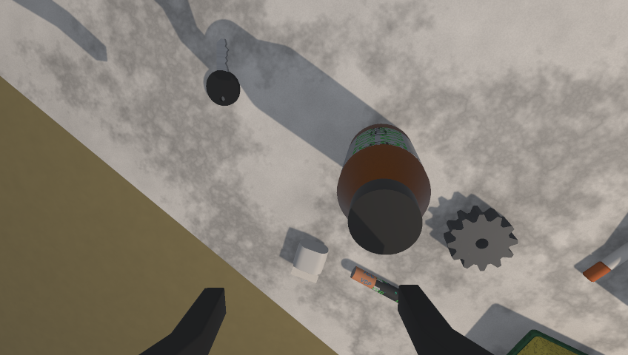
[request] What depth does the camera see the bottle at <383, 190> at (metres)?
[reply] 0.123
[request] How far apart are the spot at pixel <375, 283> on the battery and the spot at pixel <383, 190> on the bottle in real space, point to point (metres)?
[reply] 0.152
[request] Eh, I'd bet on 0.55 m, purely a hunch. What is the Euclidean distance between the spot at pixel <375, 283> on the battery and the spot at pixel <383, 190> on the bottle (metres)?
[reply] 0.152
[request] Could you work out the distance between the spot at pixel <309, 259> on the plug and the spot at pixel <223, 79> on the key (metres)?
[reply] 0.152
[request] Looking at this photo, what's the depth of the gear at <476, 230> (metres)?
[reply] 0.215
